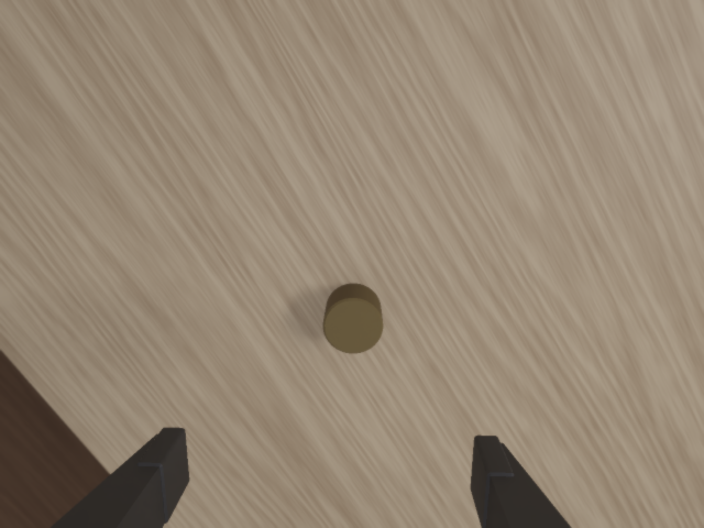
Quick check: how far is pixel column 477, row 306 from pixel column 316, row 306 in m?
Measured point to point, pixel column 477, row 306 and pixel column 316, row 306 are 0.086 m apart.
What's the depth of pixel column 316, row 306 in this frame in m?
In camera coordinates, pixel column 316, row 306 has a depth of 0.265 m.
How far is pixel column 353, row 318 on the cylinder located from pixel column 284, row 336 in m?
Measured in 3D, the distance from pixel column 353, row 318 on the cylinder to pixel column 284, row 336 is 0.05 m.
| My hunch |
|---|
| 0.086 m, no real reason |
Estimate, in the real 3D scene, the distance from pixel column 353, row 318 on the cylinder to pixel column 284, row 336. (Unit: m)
The distance from pixel column 353, row 318 on the cylinder to pixel column 284, row 336 is 0.05 m.
